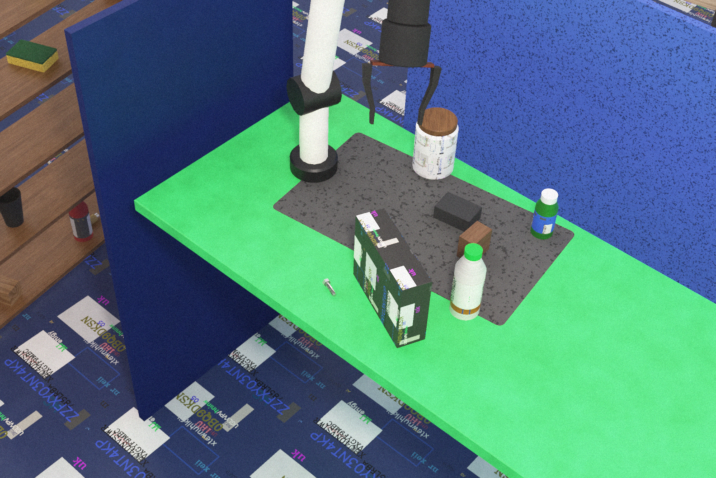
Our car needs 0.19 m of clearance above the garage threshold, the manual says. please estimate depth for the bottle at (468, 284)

Around 1.75 m.

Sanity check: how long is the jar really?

I'd say 0.14 m.

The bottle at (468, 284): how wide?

Looks like 0.05 m.

